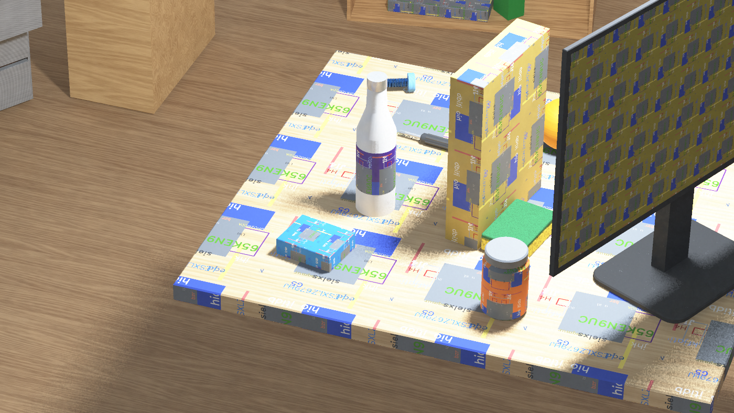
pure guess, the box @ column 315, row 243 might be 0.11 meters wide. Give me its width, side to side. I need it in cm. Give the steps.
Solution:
Depth ≈ 397.7 cm
Edges: (284, 231), (347, 254)
Size in pixels = √((347 − 284)² + (254 − 231)²) = 67 px
Focal length ≈ 2700 px
Actual size = depth × size in pixels / focal length = 397.7 × 67 / 2700 = 9.9 cm
